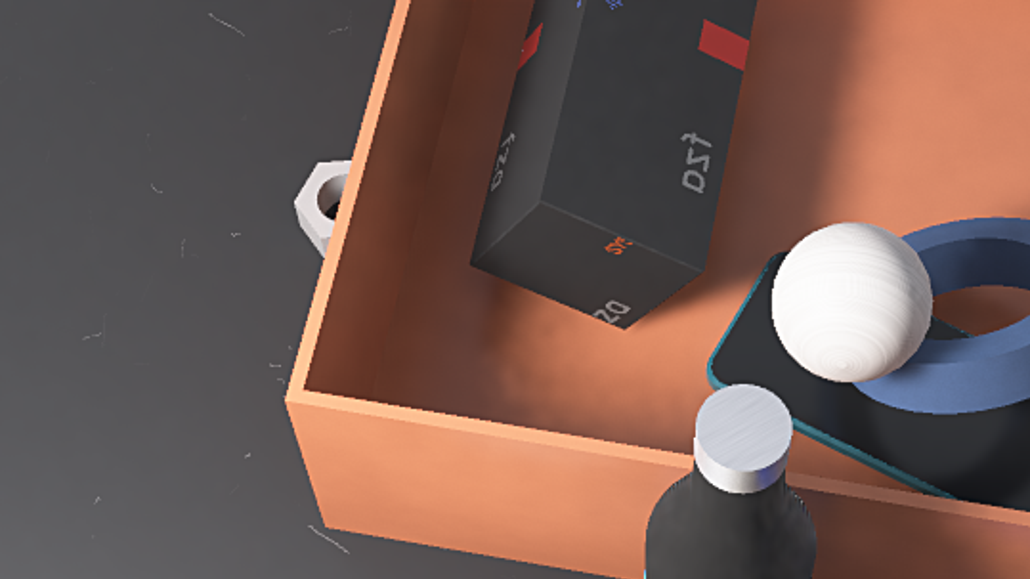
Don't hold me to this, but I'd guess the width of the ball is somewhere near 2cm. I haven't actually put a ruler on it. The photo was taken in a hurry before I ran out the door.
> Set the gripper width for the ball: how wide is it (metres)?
0.06 m
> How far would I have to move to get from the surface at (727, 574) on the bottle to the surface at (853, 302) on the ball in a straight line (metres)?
0.139 m
